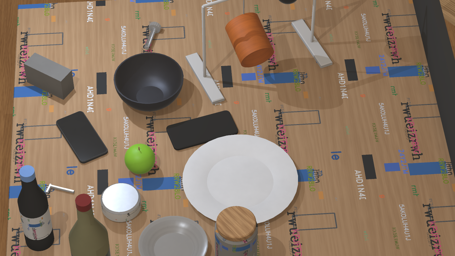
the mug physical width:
0.08 metres
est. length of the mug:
0.13 metres
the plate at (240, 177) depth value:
2.8 metres
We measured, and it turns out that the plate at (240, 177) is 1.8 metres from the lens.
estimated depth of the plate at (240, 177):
1.8 metres
